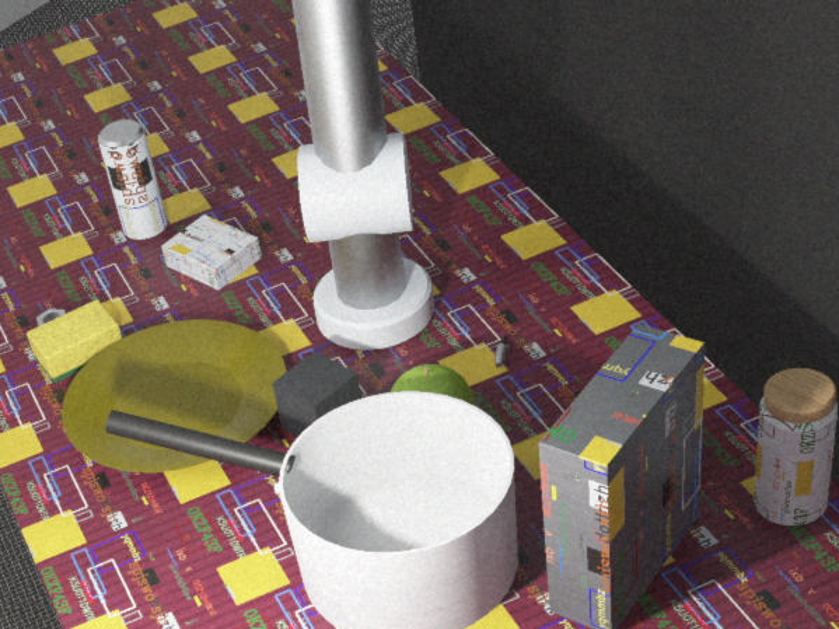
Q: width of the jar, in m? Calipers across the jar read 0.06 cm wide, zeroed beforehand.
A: About 0.06 meters, going by the photo. Is 0.06 cm a typo?
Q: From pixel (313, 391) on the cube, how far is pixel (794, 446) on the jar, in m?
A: 0.45 meters
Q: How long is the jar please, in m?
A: 0.14 meters
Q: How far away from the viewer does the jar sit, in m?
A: 1.31 meters
